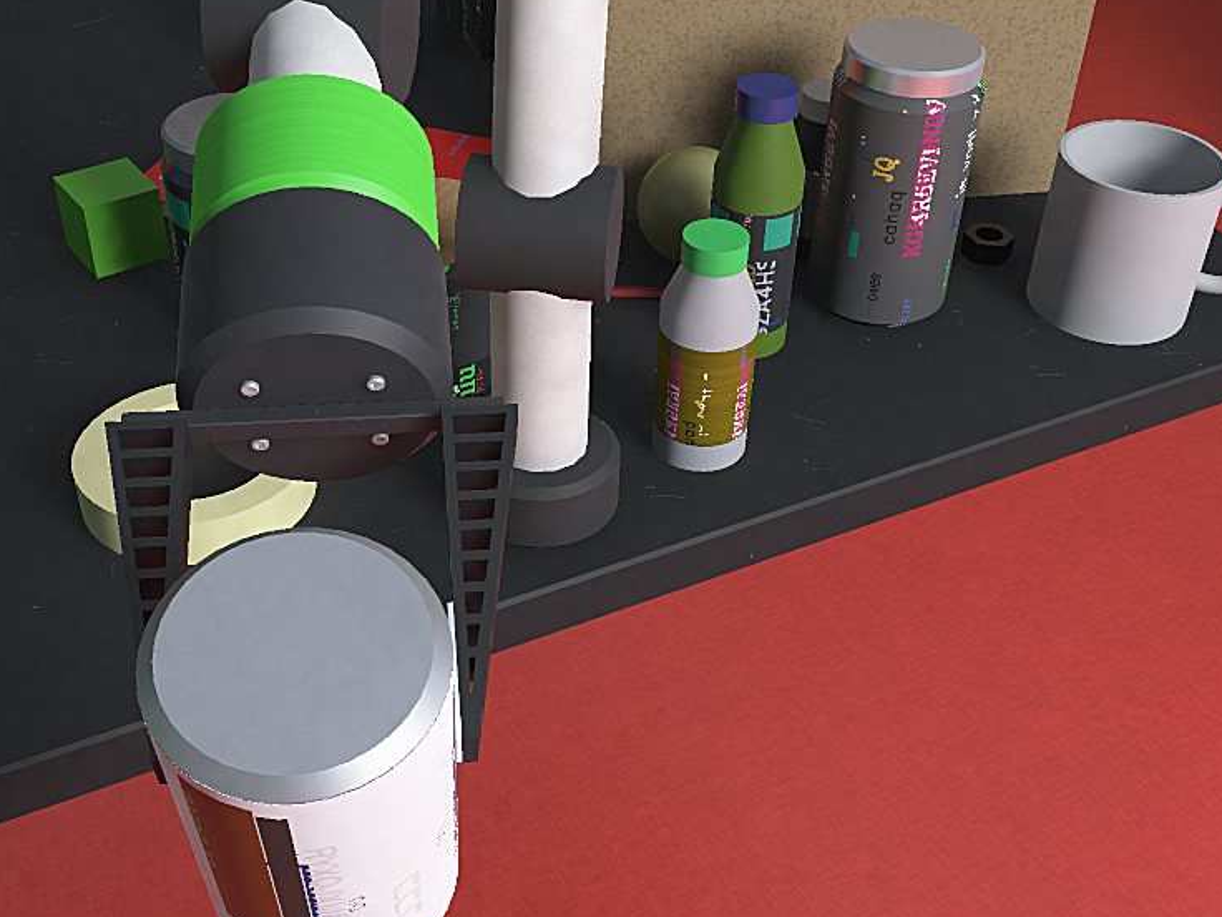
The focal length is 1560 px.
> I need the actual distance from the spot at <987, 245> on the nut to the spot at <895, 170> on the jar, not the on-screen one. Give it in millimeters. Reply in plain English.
They're about 136 millimetres apart.
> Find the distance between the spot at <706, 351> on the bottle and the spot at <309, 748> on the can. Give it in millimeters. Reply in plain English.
Approximately 426 millimetres.
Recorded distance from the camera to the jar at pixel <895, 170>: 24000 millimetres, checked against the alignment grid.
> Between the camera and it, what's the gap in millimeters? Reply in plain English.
That 24000 millimetres doesn't fit this picture. I'd estimate 792 millimetres.
